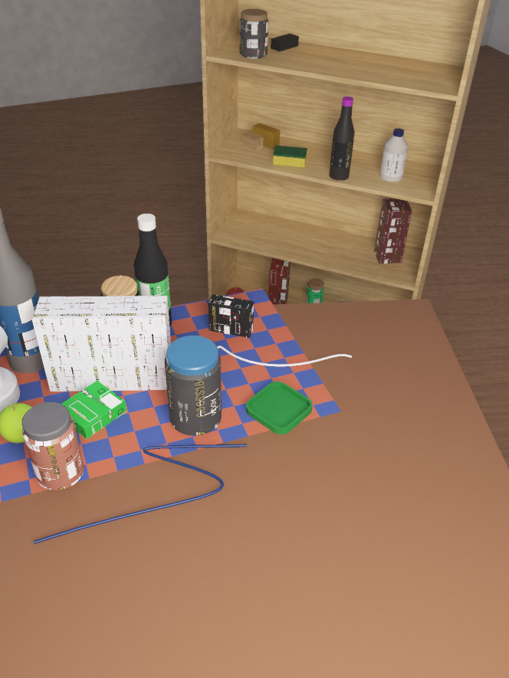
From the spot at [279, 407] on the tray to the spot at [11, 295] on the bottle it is 47.3 cm.
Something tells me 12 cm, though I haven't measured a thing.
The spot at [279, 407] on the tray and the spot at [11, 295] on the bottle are 47.3 cm apart.
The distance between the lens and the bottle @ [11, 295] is 107.6 cm.
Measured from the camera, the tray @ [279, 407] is 113 cm away.
